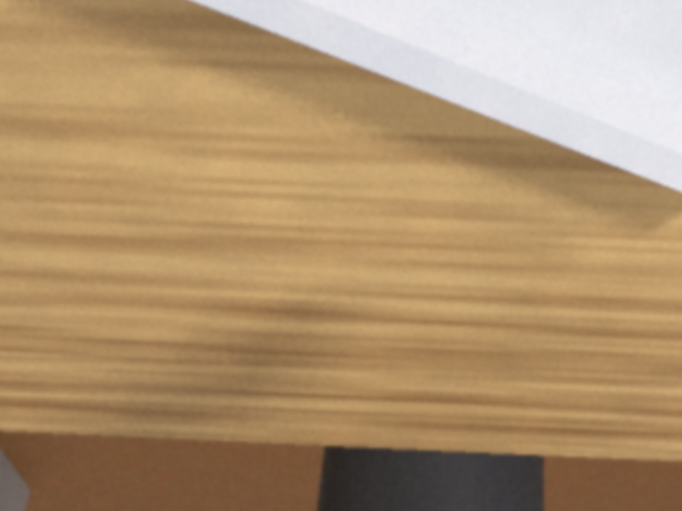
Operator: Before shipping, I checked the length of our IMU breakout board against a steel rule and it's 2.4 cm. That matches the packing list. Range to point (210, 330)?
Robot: 24.8 cm.
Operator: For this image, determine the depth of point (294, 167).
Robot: 19.8 cm.
